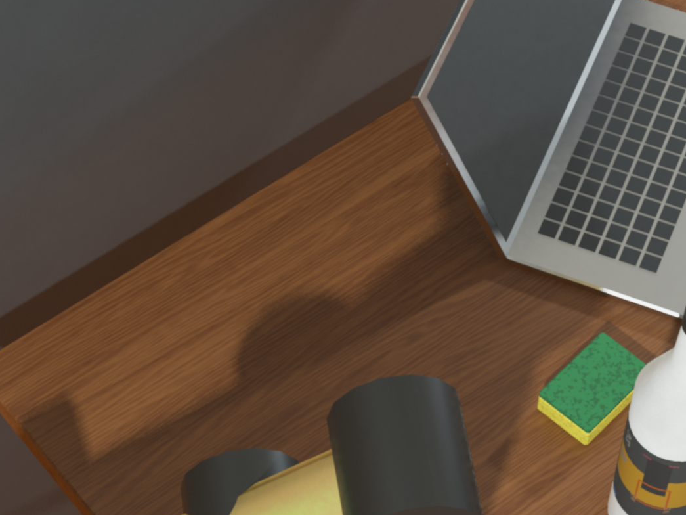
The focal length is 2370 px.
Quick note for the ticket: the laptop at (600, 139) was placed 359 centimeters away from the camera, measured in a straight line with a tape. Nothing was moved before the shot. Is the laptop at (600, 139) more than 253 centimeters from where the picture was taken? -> yes
